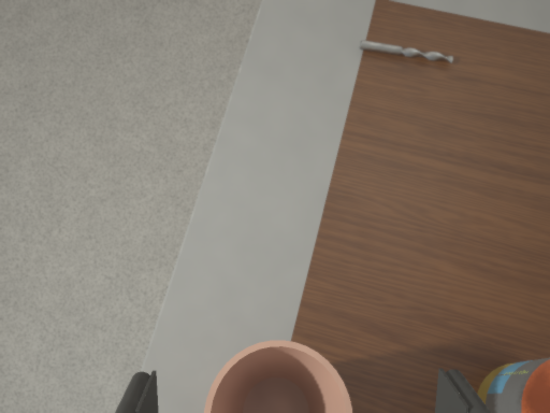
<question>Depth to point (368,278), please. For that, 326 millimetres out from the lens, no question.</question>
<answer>326 millimetres</answer>
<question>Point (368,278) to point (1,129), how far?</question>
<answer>1216 millimetres</answer>
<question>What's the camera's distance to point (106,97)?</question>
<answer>1245 millimetres</answer>
